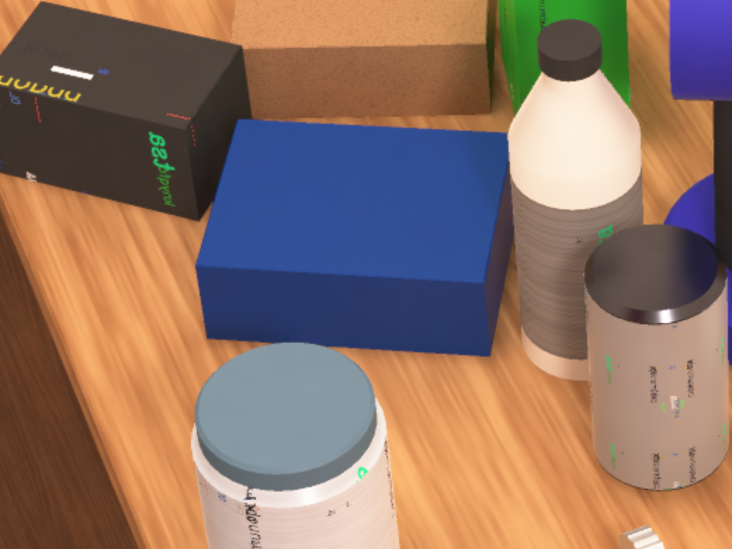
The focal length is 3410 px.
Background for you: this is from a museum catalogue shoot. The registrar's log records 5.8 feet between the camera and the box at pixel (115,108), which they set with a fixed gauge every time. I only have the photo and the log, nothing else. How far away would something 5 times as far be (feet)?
29
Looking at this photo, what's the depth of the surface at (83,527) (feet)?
8.3
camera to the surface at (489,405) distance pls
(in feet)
5.5
